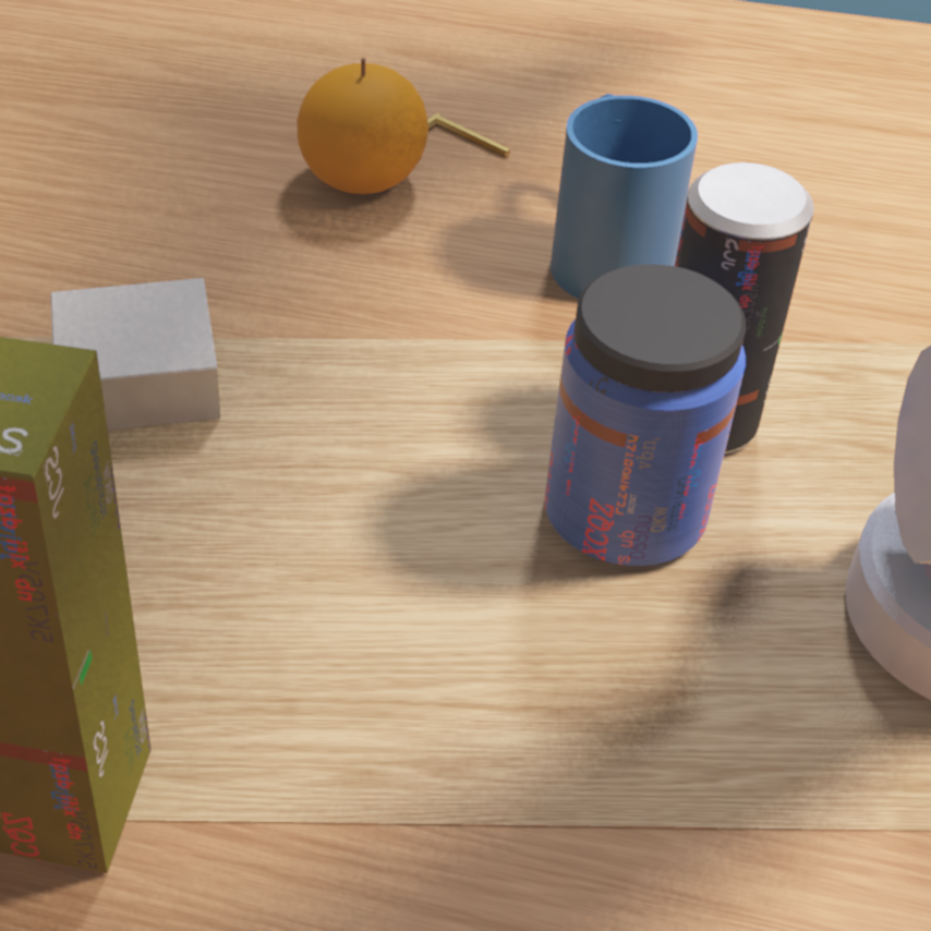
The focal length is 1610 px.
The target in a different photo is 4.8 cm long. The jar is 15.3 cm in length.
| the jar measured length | 15.3 cm |
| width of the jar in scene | 8.3 cm |
